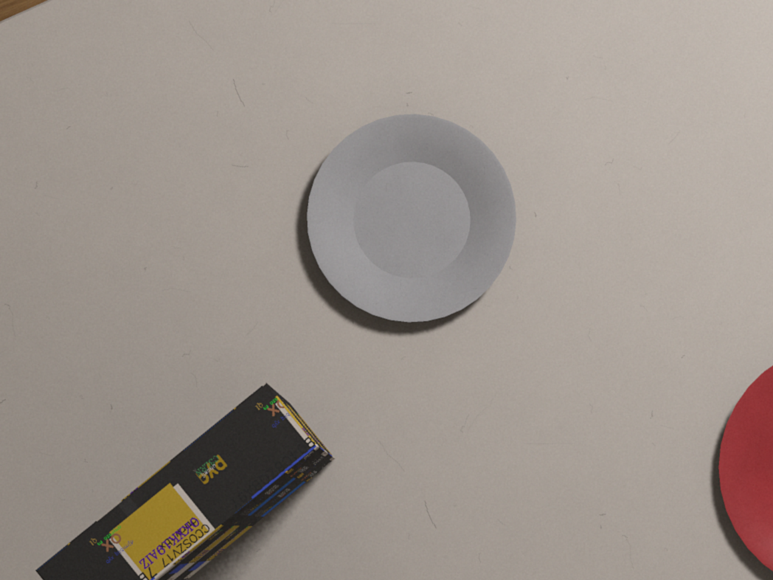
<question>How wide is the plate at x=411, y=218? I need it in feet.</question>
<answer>0.5 feet</answer>
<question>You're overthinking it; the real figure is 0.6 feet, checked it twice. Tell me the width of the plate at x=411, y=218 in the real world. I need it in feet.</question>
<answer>0.6 feet</answer>
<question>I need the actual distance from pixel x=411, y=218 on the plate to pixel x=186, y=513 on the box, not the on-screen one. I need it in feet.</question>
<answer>1.5 feet</answer>
